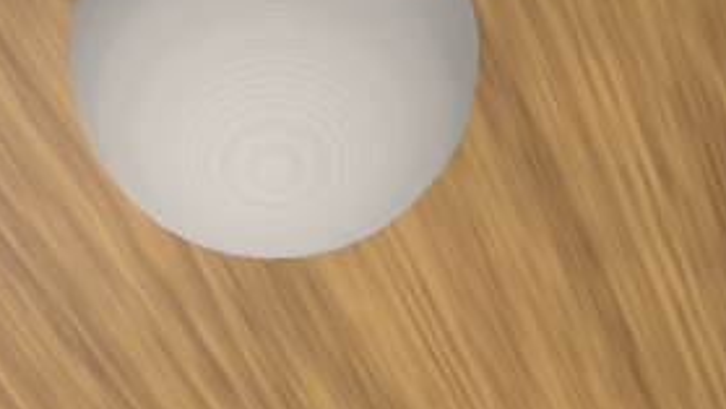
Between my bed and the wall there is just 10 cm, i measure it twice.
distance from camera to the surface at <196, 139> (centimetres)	21.7
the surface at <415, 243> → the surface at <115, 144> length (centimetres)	9.9
